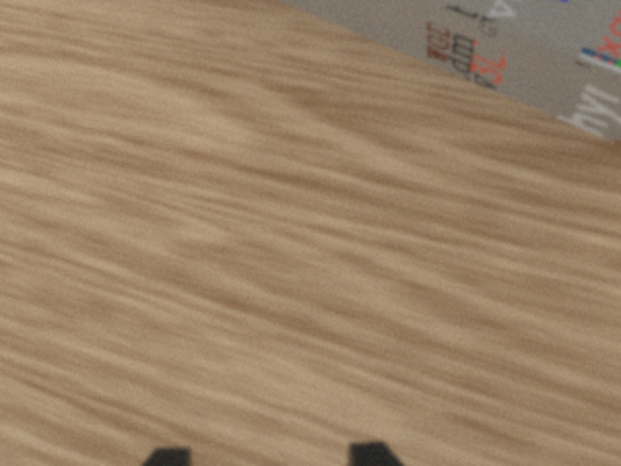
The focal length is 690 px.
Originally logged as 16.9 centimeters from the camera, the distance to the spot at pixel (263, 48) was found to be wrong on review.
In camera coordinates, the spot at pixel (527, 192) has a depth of 19.3 centimeters.
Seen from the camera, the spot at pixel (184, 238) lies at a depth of 20.6 centimeters.
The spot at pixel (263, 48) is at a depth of 22.2 centimeters.
